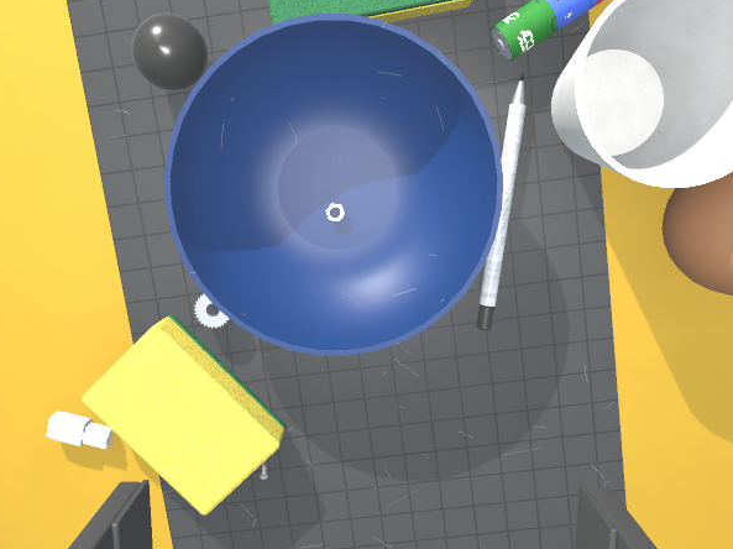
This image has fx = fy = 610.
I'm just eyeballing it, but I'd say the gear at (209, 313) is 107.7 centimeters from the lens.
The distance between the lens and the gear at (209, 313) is 35.6 centimeters.
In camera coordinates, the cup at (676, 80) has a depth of 32.9 centimeters.
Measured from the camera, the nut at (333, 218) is 35 centimeters away.
